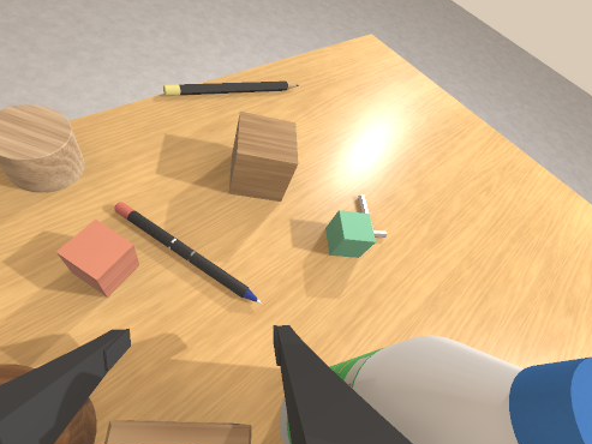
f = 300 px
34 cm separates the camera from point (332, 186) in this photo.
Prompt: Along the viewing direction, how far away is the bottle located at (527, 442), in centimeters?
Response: 7.5

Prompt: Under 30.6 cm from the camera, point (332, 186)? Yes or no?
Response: no

